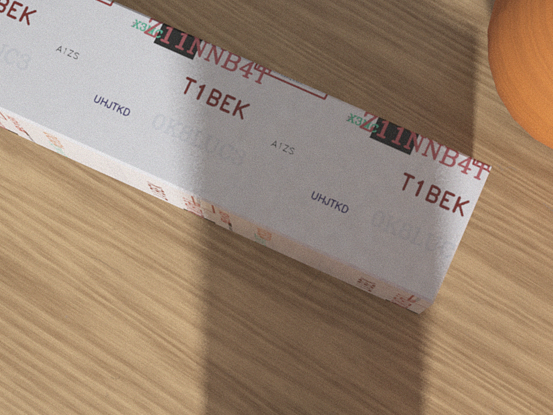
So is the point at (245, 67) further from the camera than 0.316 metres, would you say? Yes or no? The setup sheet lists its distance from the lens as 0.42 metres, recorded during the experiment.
yes
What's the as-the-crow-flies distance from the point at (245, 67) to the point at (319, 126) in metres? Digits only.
0.036
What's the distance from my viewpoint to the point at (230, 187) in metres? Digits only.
0.412
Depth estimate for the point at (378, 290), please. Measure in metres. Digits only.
0.43
